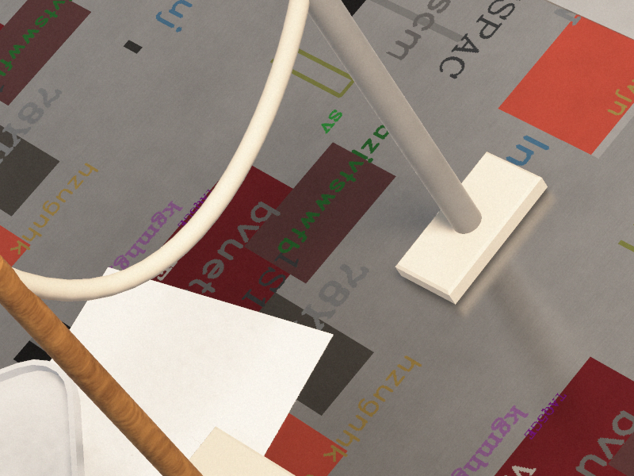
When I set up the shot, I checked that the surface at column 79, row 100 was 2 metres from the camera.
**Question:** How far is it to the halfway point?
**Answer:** 1 metre

